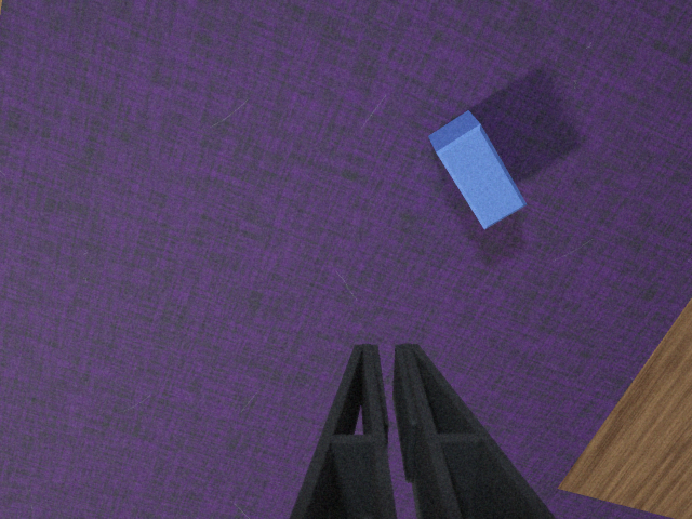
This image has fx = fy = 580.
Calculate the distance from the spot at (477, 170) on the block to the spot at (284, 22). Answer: 88 millimeters
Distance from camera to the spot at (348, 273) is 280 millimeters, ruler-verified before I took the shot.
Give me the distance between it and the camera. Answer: 280 millimeters
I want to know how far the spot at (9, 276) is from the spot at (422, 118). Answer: 209 millimeters
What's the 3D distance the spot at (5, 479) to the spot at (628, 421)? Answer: 359 millimeters
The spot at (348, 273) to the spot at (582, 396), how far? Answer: 148 millimeters
